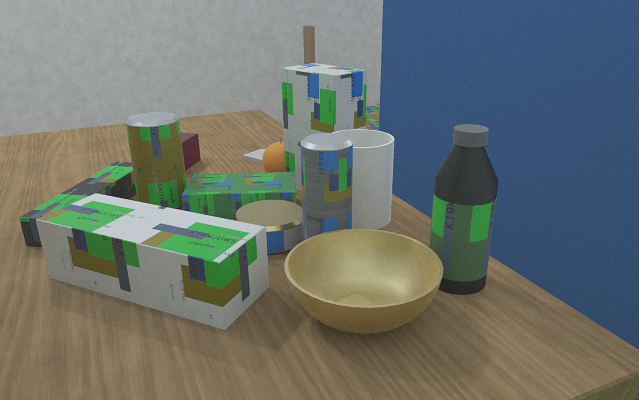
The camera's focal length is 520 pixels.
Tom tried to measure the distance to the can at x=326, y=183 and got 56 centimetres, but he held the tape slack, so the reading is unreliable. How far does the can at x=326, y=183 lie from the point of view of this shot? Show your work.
True span ≈ 5.1 cm
Edge pixels: (301, 187), (352, 185)
Apparent span = sqrt((352 - 301)^2 + (187 - 185)^2) = 51 px
Depth = focal length * true span / apparent span = 520 * 5.1 / 51 = 52.0 cm
